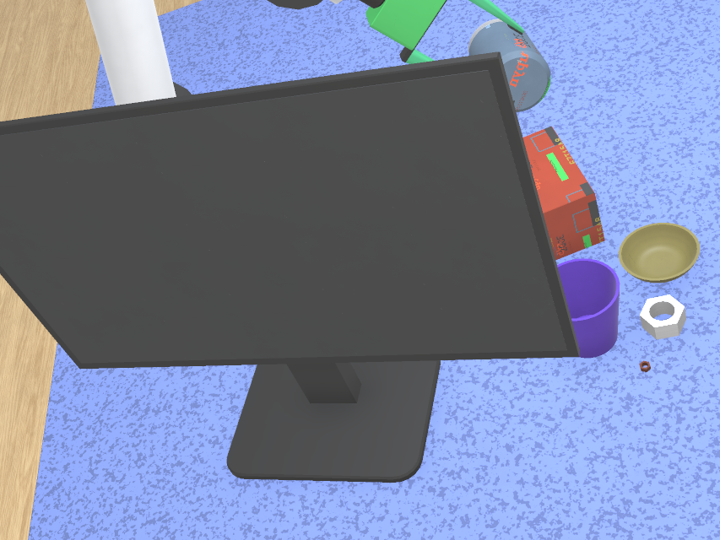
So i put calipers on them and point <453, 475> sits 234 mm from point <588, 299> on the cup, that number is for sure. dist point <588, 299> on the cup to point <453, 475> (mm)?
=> 234 mm
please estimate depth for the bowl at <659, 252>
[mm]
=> roughly 1107 mm
